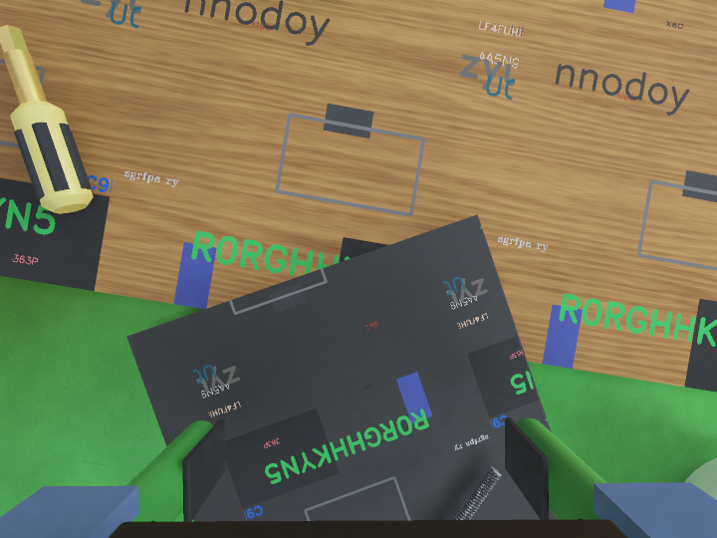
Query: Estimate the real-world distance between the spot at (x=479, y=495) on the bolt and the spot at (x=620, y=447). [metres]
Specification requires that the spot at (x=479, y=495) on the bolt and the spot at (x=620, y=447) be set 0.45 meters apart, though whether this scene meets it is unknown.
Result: ~0.08 meters
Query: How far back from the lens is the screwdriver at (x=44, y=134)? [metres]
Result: ~0.17 meters
